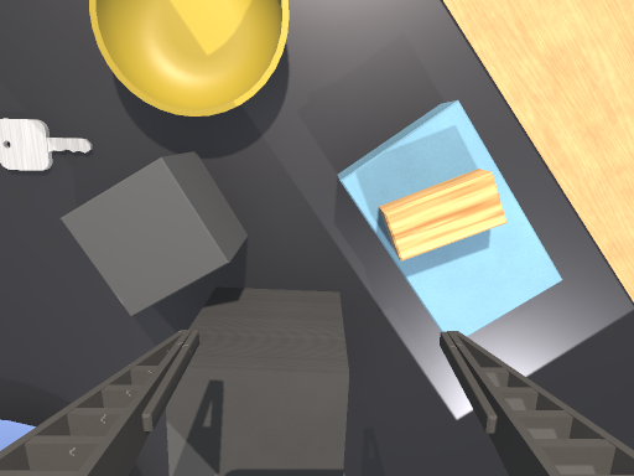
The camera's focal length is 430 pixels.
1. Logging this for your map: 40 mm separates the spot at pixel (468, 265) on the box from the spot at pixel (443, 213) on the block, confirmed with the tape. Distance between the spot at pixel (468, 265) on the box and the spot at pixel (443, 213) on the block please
40 mm.
